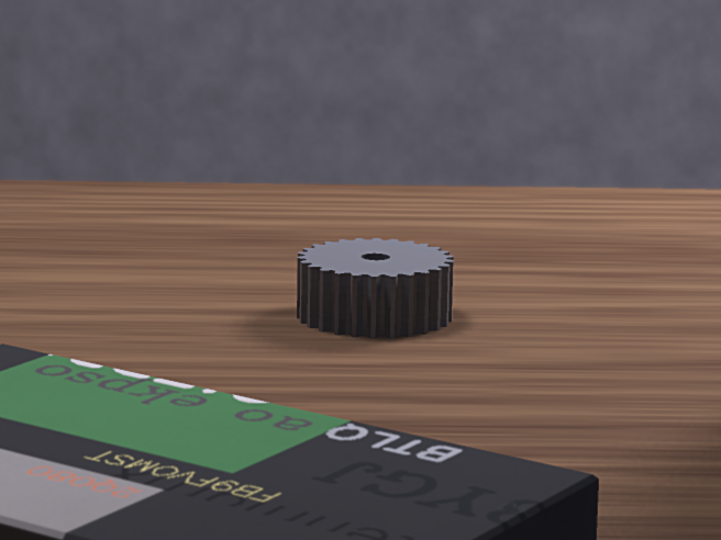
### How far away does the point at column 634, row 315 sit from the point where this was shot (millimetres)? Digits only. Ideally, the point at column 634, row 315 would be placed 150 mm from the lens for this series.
773

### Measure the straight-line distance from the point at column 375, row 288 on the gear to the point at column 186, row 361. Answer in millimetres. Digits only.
60

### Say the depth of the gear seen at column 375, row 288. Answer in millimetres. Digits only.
740

